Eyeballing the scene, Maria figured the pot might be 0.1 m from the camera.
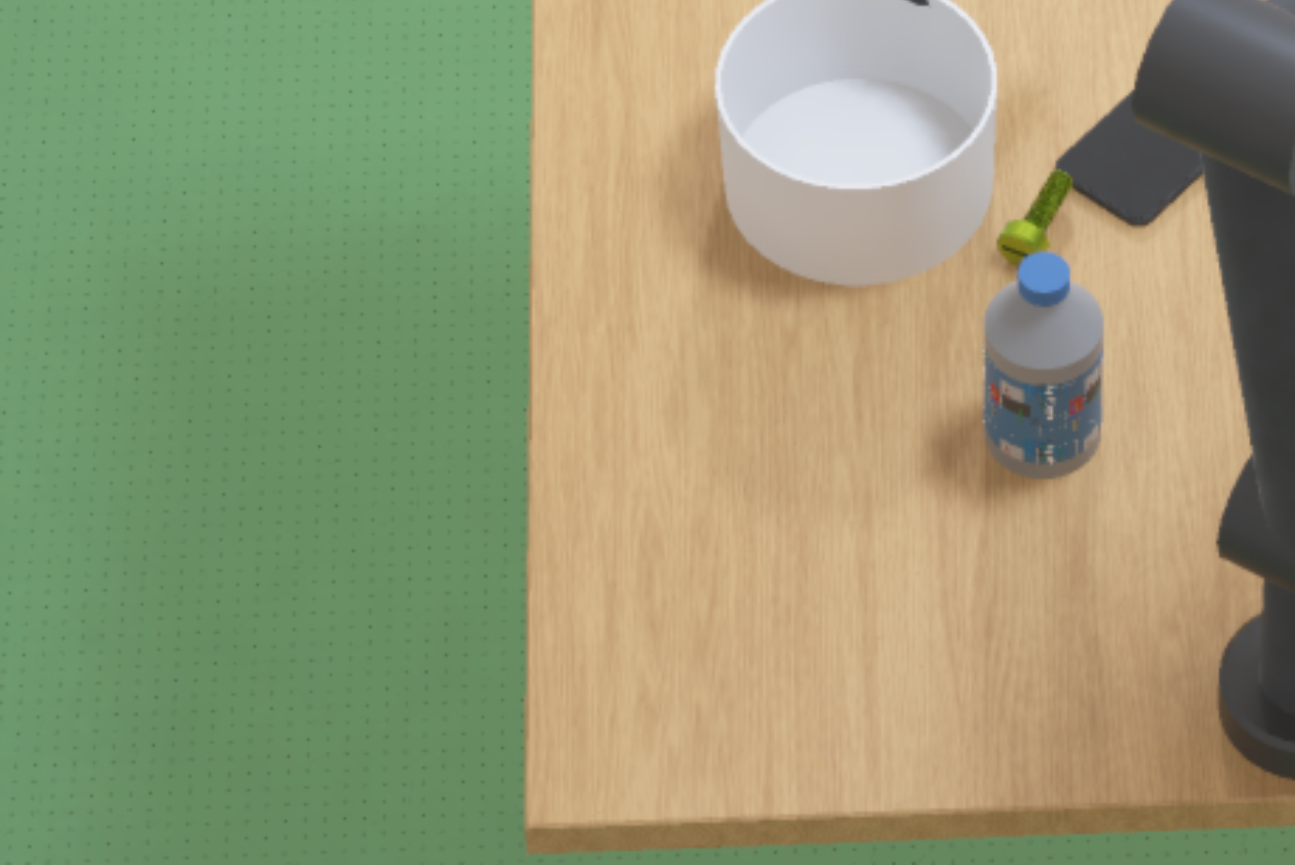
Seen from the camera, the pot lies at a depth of 3.9 m.
